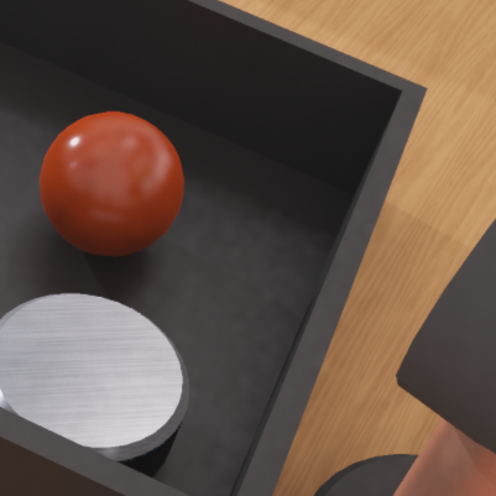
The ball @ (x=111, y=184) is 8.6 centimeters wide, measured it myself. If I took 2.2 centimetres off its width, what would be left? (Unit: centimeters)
6.4 centimetres
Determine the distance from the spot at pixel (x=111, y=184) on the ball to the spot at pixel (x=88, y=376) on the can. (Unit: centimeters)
12.5 centimetres
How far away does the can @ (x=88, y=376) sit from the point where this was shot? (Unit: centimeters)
67.6 centimetres
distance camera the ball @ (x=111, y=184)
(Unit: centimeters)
74.8 centimetres
